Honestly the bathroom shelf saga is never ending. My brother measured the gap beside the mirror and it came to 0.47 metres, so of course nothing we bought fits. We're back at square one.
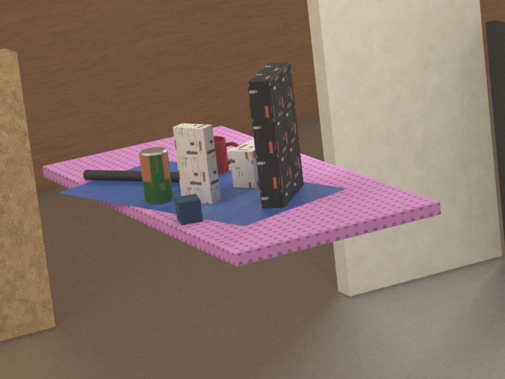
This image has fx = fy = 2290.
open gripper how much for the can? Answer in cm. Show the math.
Depth ≈ 529.1 cm
Edge pixels: (142, 177), (170, 173)
Apparent size = √((170 − 142)² + (177 − 173)²) = 28 px
Actual size = depth × apparent size / focal length = 529.1 × 28 / 2290 = 6.5 cm
